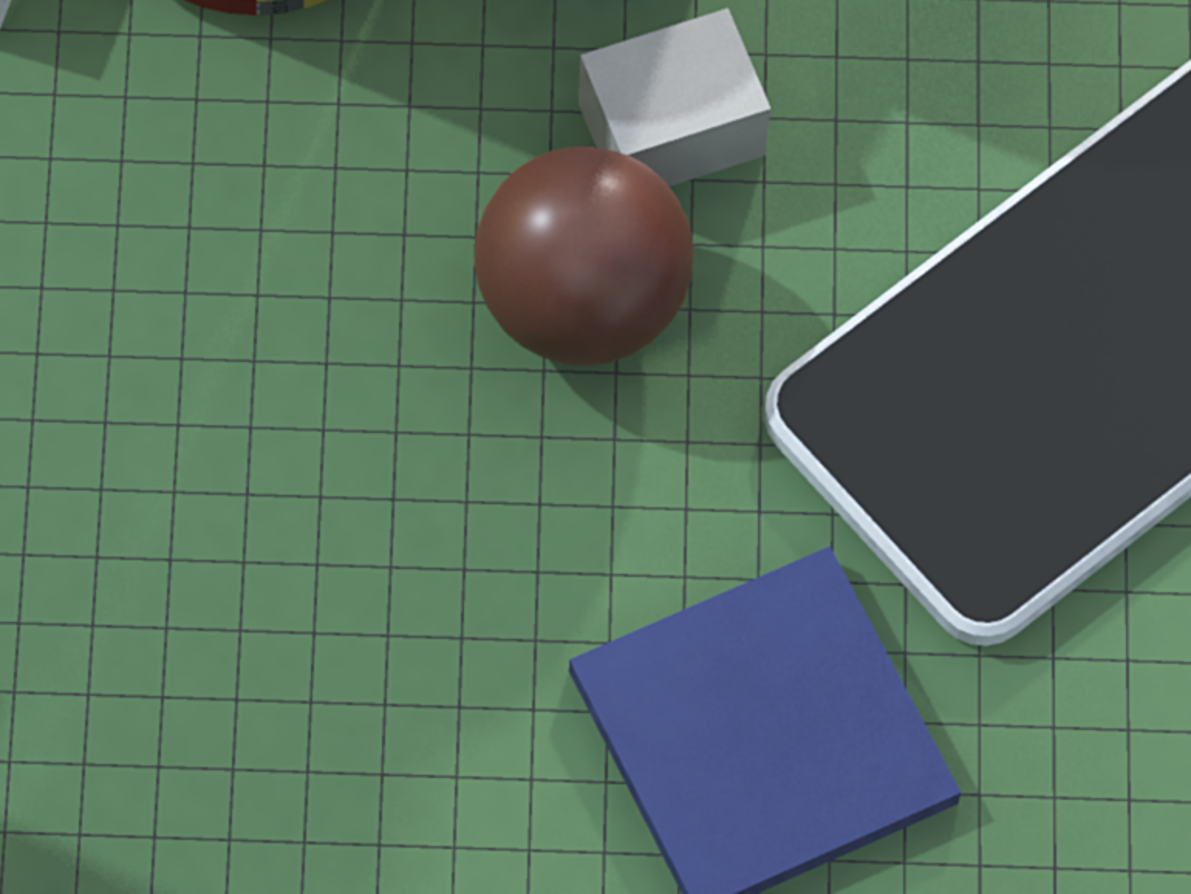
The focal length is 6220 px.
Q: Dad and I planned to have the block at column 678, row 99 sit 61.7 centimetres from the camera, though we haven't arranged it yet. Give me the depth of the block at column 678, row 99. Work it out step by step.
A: True size: about 3.5 cm
Endpoints: (591, 131), (757, 78)
Apparent size = sqrt((757 - 591)^2 + (131 - 78)^2) = 174 px
Depth = focal length * true size / apparent size = 6220 * 3.5 / 174 = 125.1 cm
